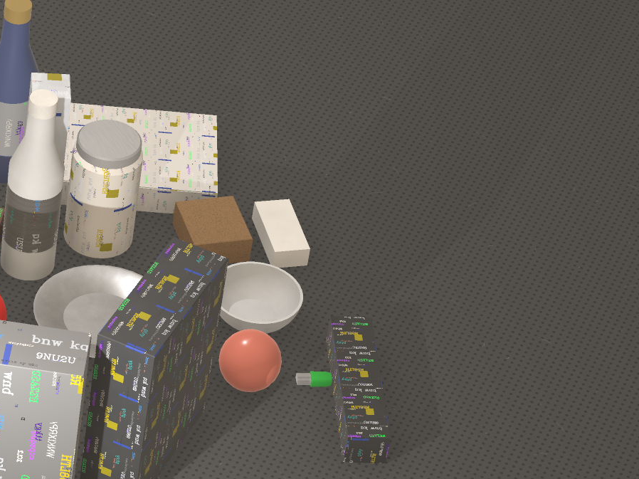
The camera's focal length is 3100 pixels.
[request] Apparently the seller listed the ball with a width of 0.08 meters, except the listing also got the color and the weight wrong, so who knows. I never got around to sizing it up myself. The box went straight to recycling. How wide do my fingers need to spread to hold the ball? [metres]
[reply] Approx. 0.07 meters.
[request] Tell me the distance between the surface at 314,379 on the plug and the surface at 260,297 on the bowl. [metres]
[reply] Approx. 0.14 meters.
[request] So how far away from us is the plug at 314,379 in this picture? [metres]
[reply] Approx. 3.32 meters.
